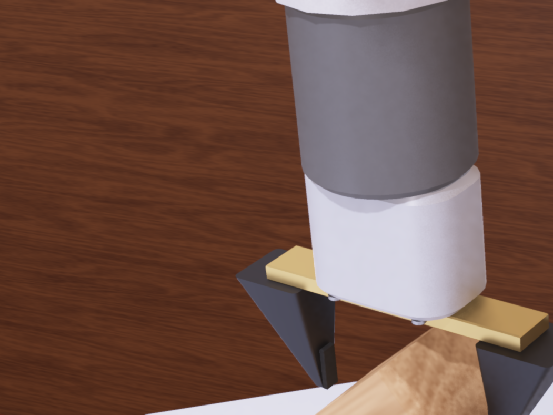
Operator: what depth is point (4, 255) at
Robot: 357.4 centimeters
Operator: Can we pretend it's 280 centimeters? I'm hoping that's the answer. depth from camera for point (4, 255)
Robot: 357.4 centimeters
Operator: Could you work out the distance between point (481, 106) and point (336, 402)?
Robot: 252.3 centimeters
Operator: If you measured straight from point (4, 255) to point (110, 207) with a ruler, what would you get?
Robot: 28.9 centimeters
